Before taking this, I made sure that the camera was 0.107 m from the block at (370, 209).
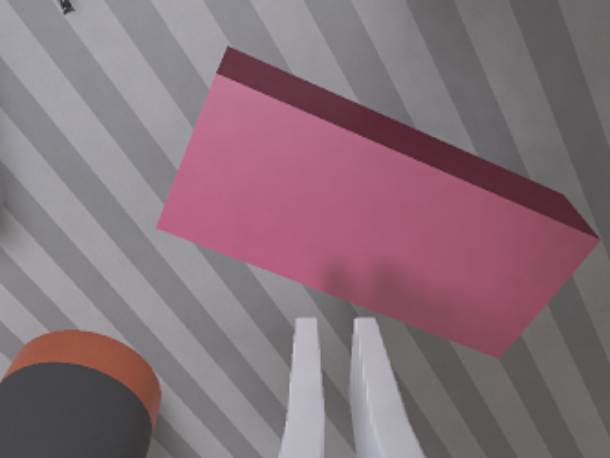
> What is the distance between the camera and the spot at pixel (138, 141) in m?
~0.119 m
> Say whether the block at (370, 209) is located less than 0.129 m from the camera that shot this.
Yes
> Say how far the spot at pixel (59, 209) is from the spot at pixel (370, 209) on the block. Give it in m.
~0.068 m
